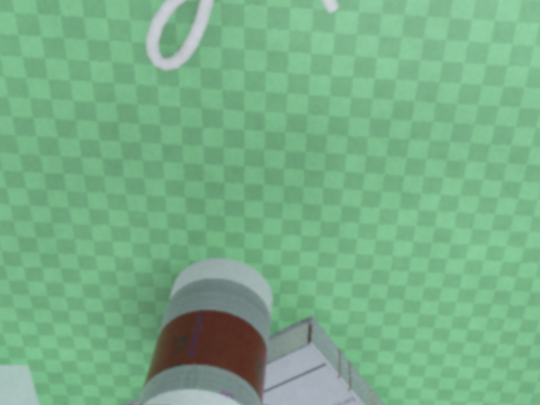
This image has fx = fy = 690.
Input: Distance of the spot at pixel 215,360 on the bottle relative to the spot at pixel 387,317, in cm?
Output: 10.3
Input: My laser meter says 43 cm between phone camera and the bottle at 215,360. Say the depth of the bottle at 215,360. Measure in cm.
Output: 43
